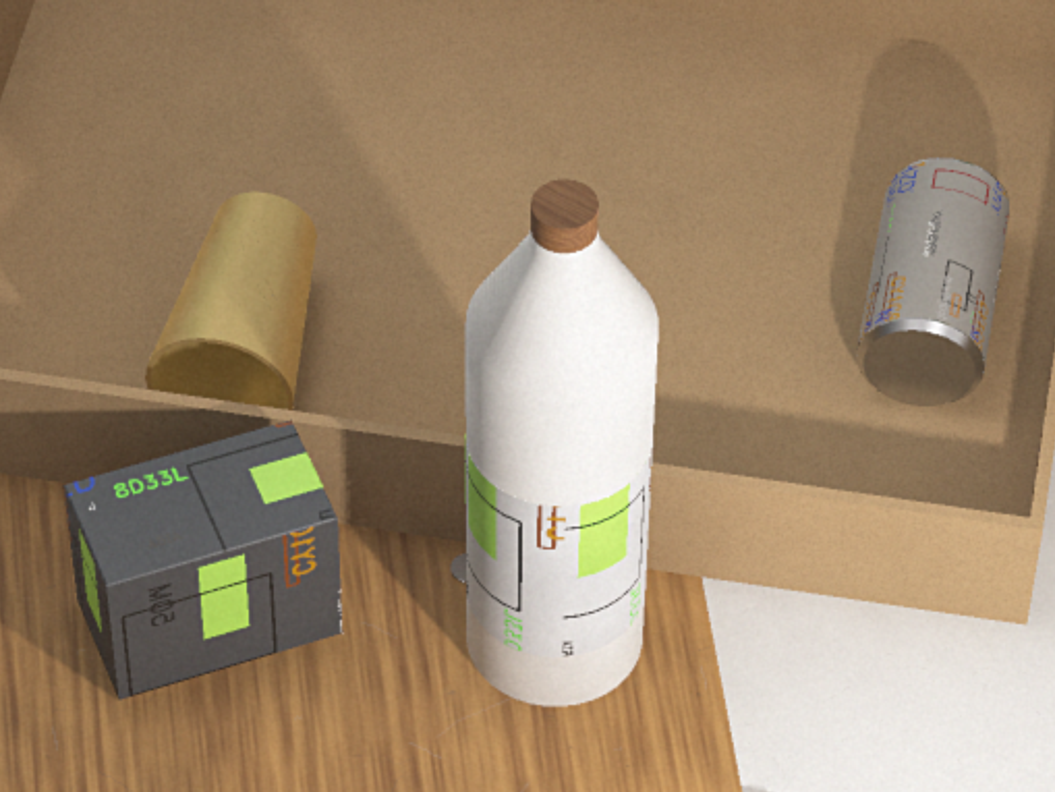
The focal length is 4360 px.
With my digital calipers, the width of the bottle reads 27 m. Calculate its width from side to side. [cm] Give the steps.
27 m can't be right, so I'll go by the picture.
Depth ~ 202.1 cm
Endpoints: (467, 443), (651, 443)
Apparent span = 651 - 467 = 184 px
True span = depth * apparent span / focal length = 202.1 * 184 / 4360 = 8.5 cm
